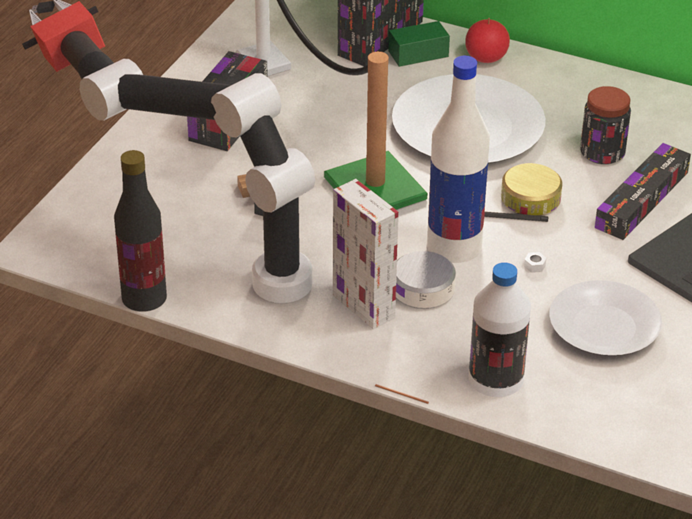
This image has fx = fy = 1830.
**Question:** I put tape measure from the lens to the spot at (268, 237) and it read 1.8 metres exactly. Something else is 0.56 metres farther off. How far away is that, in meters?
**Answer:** That would be 2.36 metres.

